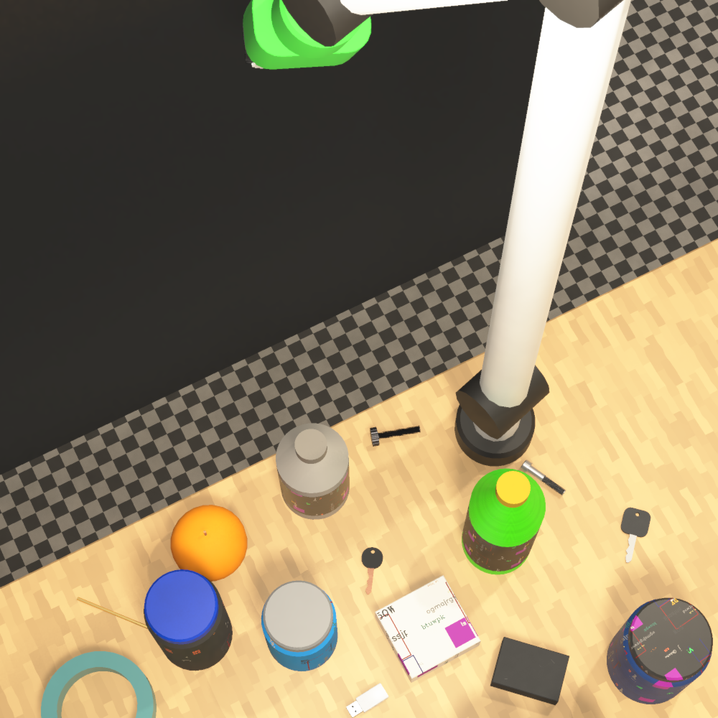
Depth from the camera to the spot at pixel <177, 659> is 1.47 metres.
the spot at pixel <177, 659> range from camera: 1.47 metres
